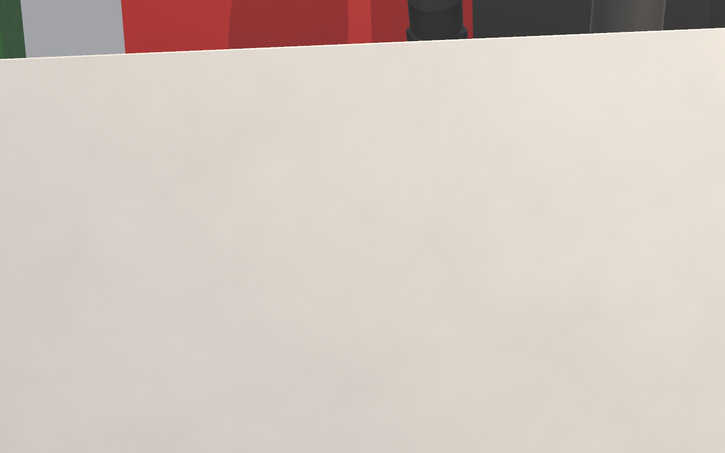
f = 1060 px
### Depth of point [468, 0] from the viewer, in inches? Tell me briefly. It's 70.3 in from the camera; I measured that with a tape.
The distance between the lens and point [468, 0] is 70.3 in.

